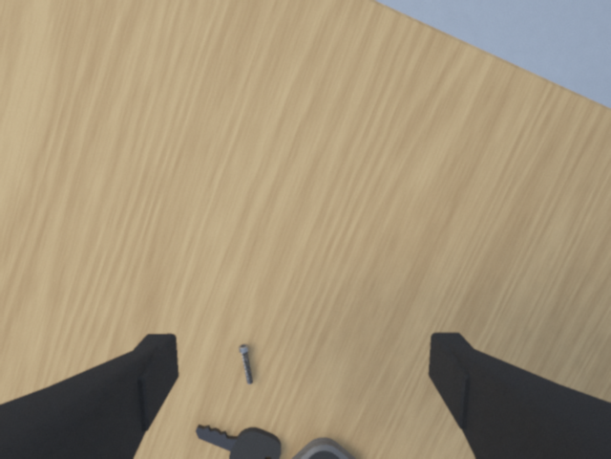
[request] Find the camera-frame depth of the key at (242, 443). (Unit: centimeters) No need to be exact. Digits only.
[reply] 18
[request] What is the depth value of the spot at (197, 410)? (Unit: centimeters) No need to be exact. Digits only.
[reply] 18
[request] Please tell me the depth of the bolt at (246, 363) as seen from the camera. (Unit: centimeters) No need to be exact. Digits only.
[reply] 17
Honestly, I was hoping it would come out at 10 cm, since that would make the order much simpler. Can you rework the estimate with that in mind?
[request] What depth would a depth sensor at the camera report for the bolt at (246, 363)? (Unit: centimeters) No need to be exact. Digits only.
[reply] 17
